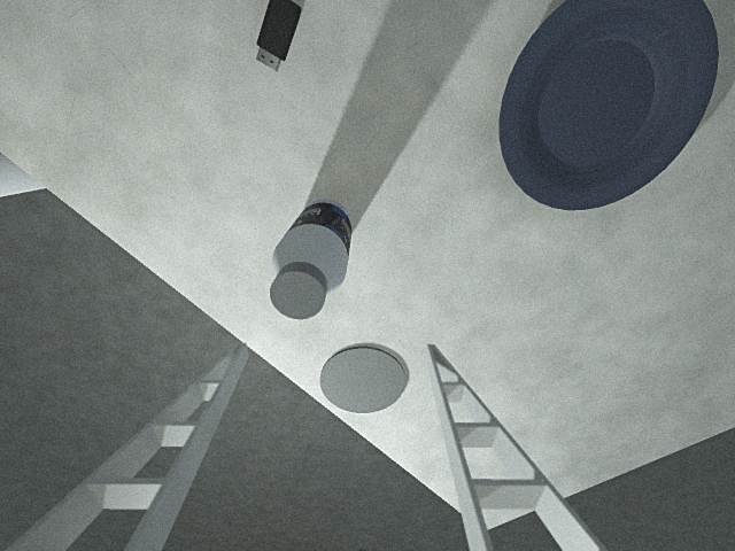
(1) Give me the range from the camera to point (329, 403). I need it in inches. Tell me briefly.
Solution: That's 15.3 in.
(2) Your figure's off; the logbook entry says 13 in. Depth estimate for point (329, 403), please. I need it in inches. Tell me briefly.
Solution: 13 in.
